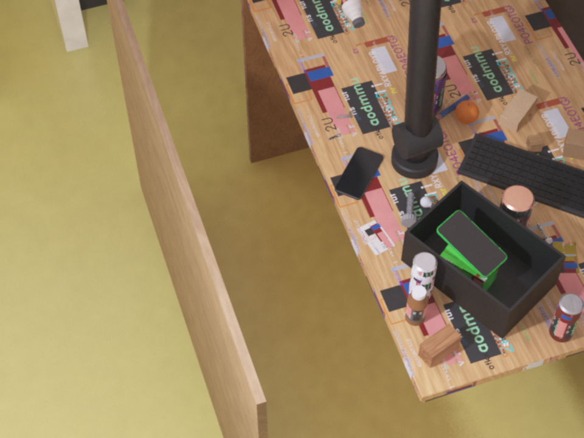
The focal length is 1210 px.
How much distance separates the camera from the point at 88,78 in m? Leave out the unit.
4.13

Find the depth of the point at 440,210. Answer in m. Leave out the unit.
2.79

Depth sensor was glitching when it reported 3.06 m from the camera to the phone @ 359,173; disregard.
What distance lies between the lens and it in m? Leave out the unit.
2.95

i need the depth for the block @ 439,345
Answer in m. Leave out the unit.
2.63

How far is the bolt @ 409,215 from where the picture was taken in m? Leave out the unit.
2.85

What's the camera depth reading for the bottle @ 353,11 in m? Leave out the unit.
2.98

